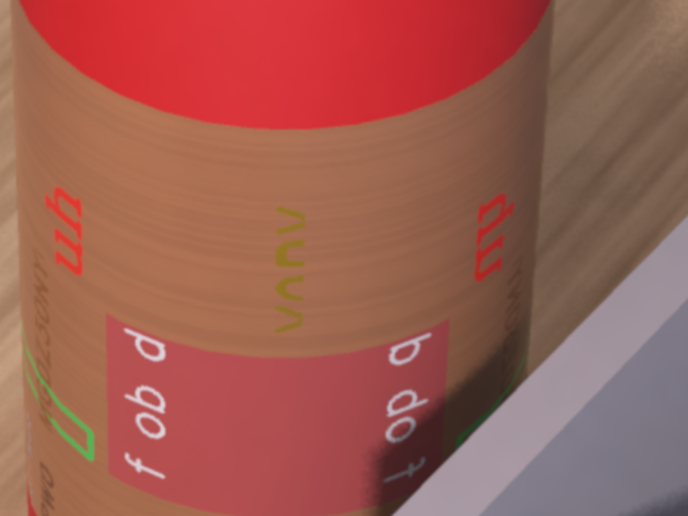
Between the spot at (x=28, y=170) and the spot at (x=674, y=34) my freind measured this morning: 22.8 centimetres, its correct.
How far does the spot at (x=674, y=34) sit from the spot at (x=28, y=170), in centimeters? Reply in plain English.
22.8 cm, as you mentioned.

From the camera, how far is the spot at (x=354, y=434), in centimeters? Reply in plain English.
The camera is 59.8 cm from the spot at (x=354, y=434).

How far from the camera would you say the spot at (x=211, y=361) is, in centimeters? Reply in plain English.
Depth: 58.7 cm.

